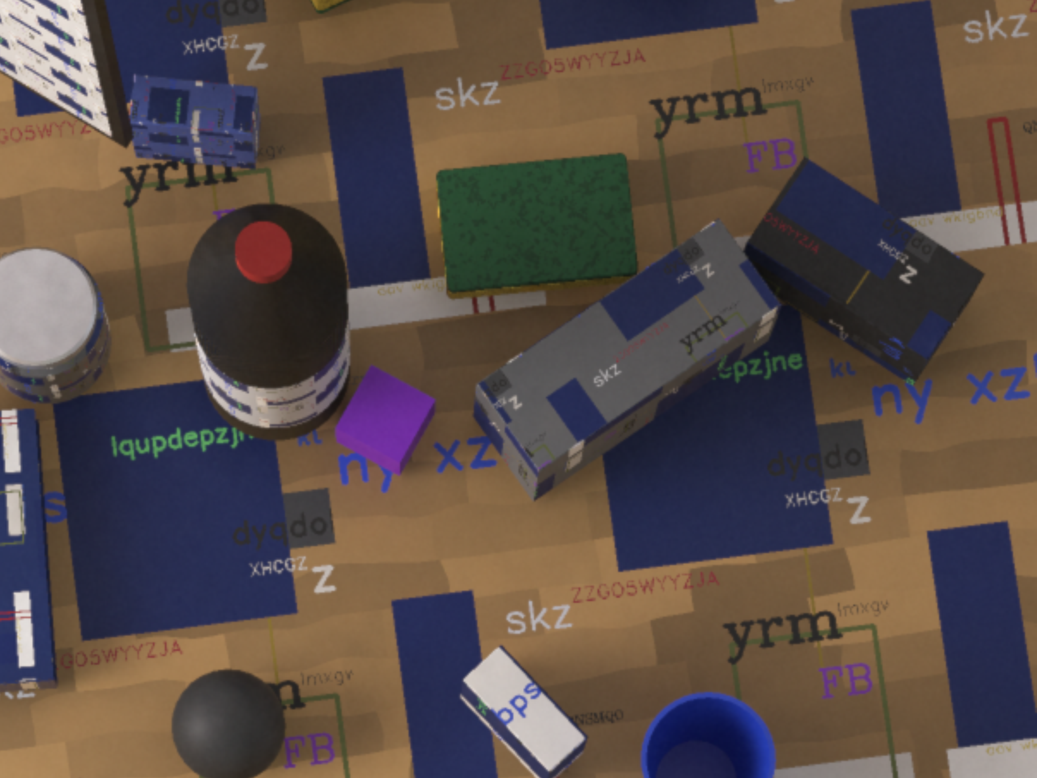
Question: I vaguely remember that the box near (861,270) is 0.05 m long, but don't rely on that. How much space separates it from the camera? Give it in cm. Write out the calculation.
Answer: Physical size ≈ 12.5 cm
Edges: (768, 212), (948, 329)
Apparent size = √((948 - 768)² + (329 - 212)²) = 215 px
Focal length ≈ 4720 px
Distance = focal length · physical size / apparent size = 4720 · 12.5 / 215 = 274.4 cm
